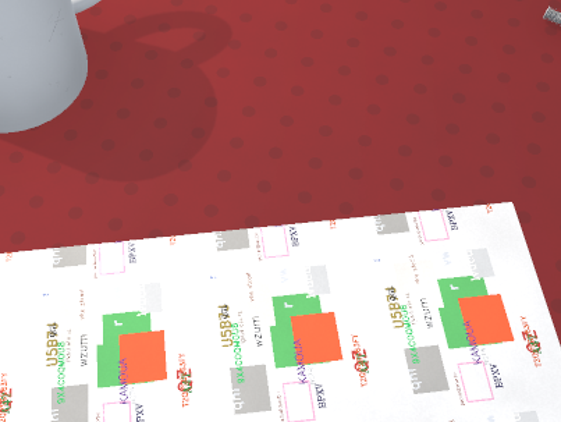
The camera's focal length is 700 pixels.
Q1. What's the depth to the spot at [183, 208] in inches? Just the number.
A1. 11

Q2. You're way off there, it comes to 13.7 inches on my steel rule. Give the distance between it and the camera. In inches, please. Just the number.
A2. 13.7

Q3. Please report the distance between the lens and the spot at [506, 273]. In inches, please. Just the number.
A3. 13.3

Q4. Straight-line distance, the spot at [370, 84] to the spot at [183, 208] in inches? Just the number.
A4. 5

